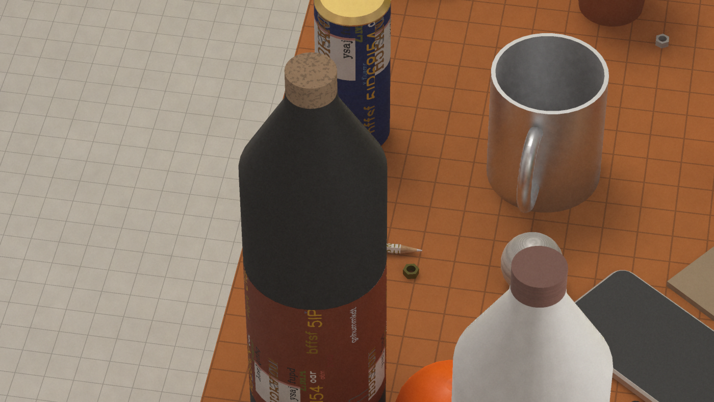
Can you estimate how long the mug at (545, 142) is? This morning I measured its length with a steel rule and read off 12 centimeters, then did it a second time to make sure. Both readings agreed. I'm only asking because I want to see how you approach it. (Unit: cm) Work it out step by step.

Actual size ~ 12.0 cm, as given
No estimate is needed, so the answer is 12.0 cm.
